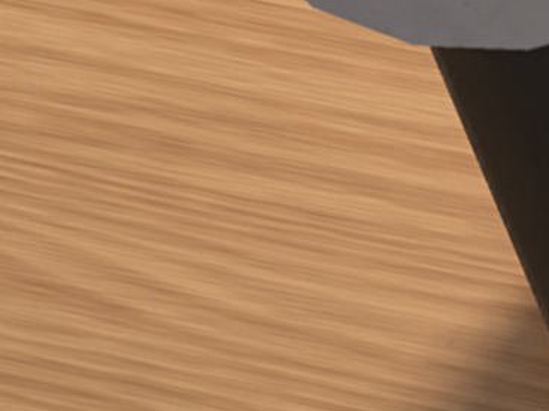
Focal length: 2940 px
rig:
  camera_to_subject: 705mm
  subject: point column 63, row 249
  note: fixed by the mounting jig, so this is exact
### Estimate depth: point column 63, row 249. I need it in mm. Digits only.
705

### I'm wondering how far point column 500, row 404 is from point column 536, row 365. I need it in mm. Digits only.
14

